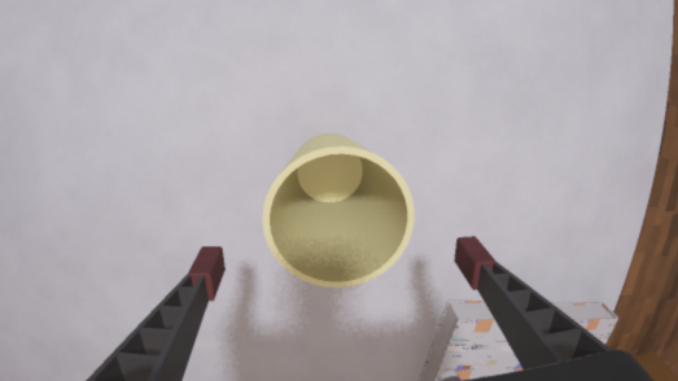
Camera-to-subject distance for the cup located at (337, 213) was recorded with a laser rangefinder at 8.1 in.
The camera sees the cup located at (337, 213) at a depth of 8.1 in.
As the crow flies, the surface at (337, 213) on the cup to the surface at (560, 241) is 5.9 in.
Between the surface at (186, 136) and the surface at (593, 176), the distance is 9.5 in.
